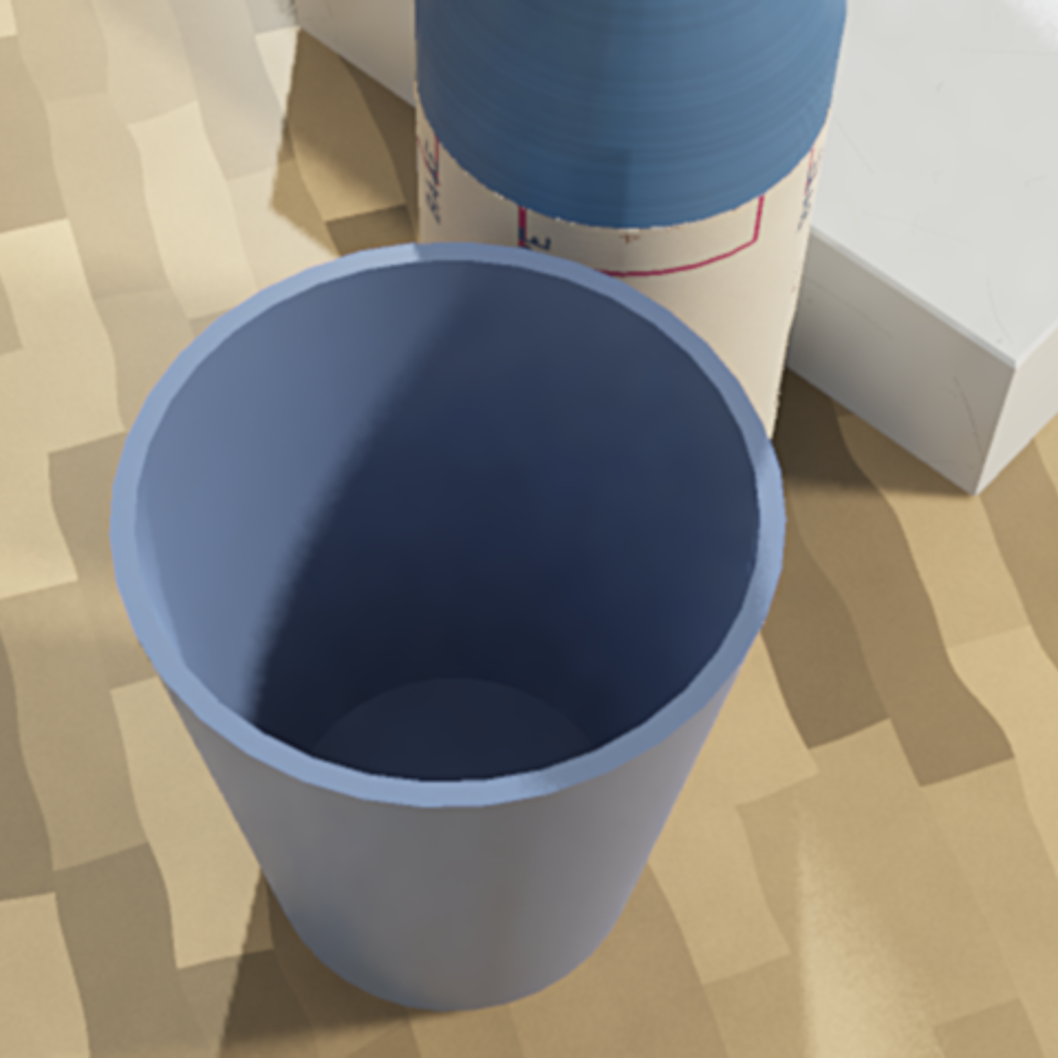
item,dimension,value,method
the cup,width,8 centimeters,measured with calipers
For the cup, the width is 8 centimeters.
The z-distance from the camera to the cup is 36.1 centimeters.
